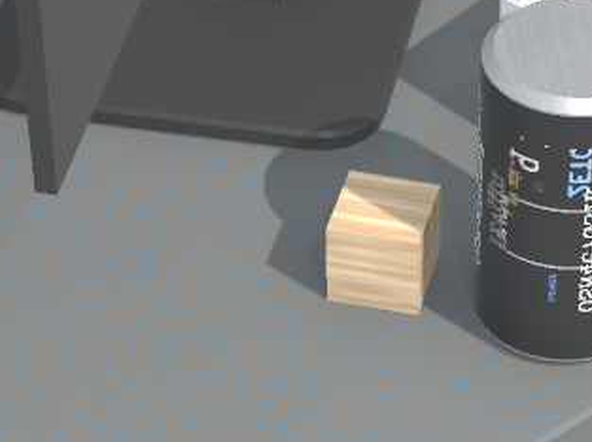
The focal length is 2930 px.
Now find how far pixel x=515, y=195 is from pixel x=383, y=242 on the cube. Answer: 68 millimetres
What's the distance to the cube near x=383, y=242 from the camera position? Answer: 1068 millimetres
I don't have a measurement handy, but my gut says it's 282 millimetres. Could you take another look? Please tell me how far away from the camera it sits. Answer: 1068 millimetres
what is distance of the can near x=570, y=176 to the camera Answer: 1004 millimetres
